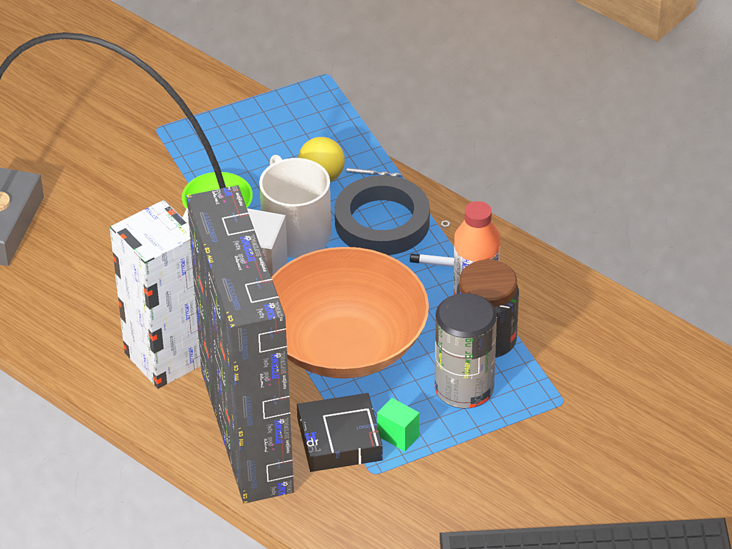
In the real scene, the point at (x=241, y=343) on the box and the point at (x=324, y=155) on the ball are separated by 0.53 meters, point to point.
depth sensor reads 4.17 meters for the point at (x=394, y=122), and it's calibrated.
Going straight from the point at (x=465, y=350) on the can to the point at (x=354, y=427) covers 0.15 meters.
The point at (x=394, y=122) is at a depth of 4.17 meters.
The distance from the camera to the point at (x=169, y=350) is 2.73 meters.
